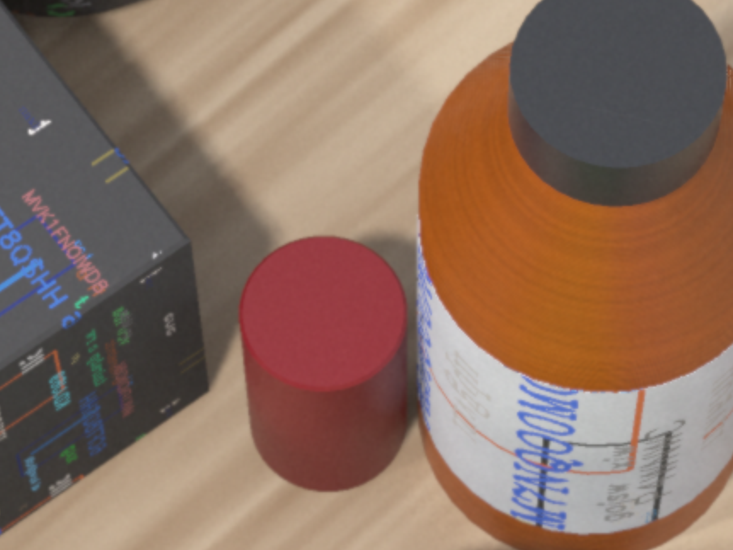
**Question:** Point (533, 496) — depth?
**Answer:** 63 centimetres.

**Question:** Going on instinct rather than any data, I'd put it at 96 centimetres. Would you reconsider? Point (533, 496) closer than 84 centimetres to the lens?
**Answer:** Yep.

